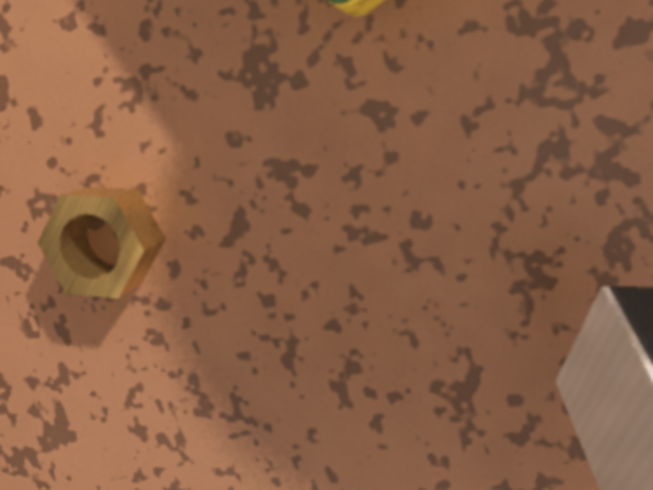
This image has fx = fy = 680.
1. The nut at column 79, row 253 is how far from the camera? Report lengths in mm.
131 millimetres
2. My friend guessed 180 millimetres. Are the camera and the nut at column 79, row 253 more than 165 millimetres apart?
no
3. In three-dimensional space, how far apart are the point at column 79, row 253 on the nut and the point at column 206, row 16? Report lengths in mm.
52 millimetres
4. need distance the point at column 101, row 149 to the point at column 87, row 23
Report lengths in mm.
24 millimetres
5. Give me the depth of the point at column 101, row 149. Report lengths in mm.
130 millimetres
